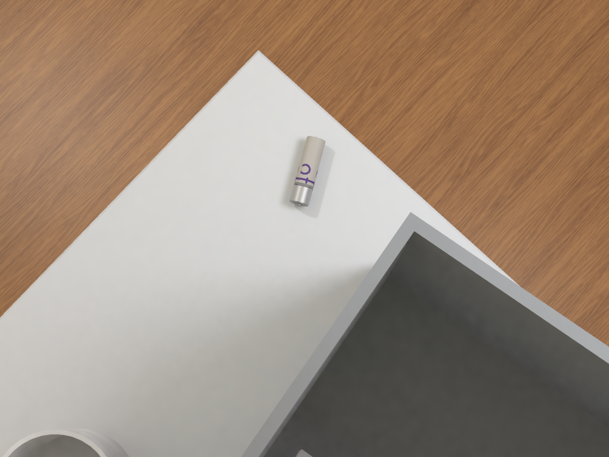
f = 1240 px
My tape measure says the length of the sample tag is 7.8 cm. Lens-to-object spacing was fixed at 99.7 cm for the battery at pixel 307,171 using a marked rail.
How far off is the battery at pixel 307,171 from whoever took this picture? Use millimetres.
997 mm

